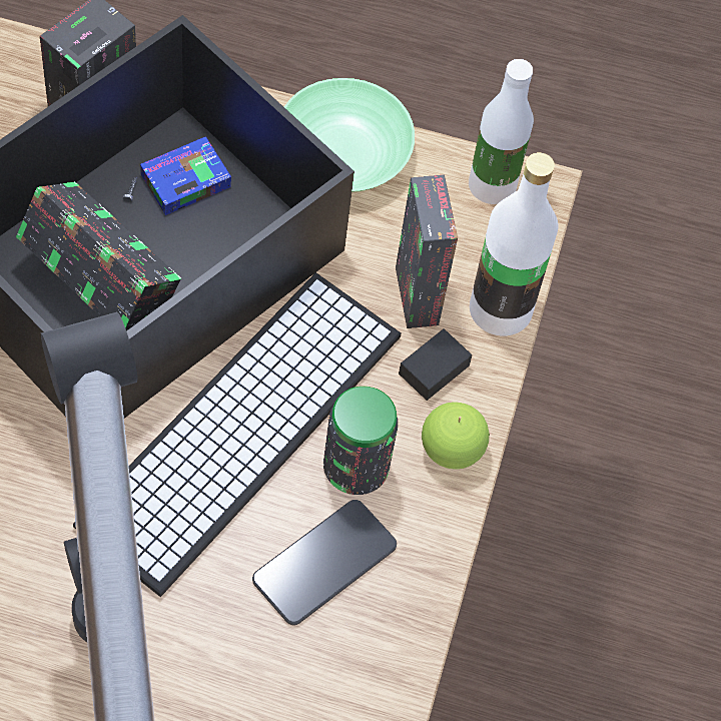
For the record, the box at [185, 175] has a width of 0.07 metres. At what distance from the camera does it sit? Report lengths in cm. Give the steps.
Physical span ≈ 7.0 cm (as stated)
Edge pixels: (150, 190), (221, 160)
Apparent span = sqrt((221 - 150)^2 + (190 - 160)^2) = 77 px
Focal length ≈ 1910 px
Distance = focal length * physical span / apparent span = 1910 * 7.0 / 77 = 173.6 cm
